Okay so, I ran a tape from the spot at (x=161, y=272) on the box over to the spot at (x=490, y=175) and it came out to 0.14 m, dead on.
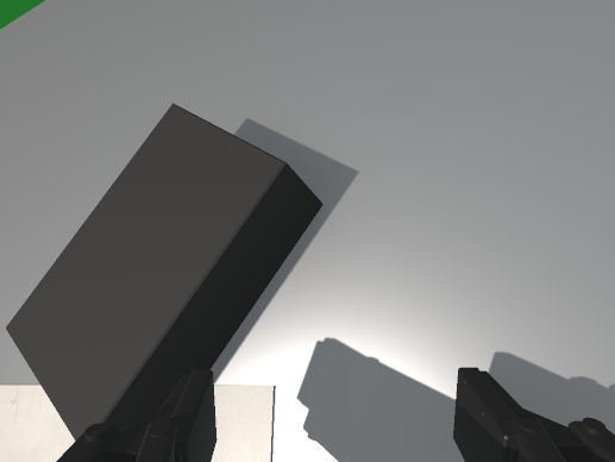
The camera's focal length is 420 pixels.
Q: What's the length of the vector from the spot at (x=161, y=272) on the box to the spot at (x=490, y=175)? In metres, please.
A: 0.14 m
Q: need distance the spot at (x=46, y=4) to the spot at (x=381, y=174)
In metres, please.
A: about 0.399 m
